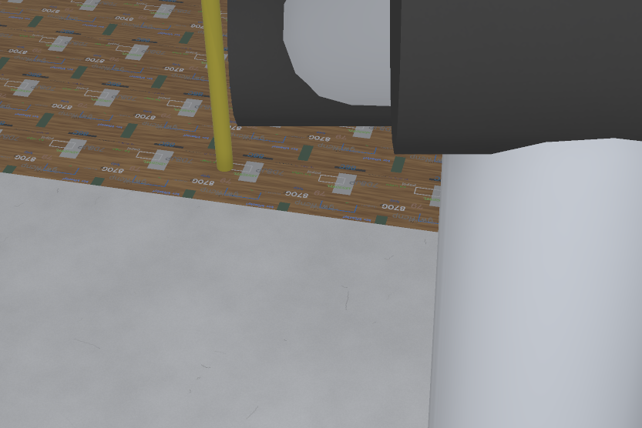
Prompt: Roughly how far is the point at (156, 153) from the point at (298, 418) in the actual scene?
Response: The direct distance between the point at (156, 153) and the point at (298, 418) works out to 145.8cm.

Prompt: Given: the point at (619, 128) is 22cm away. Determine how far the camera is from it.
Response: Relative to the camera, the point at (619, 128) sits at a depth of 22cm.

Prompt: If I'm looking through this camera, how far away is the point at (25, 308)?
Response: The point at (25, 308) is at a depth of 66.6cm.

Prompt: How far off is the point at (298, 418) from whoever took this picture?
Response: In camera coordinates, the point at (298, 418) has a depth of 59.9cm.

